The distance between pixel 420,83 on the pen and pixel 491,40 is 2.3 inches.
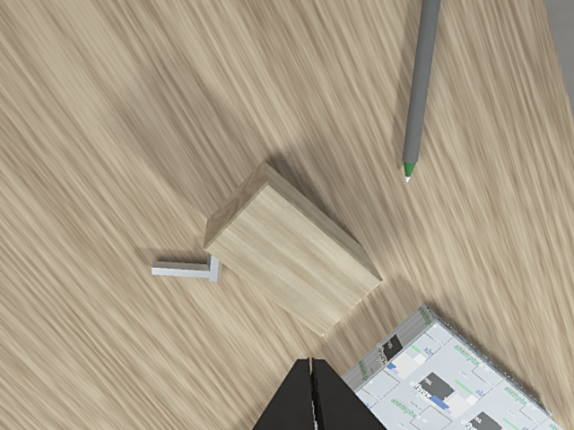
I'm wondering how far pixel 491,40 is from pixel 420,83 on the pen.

2.3 inches

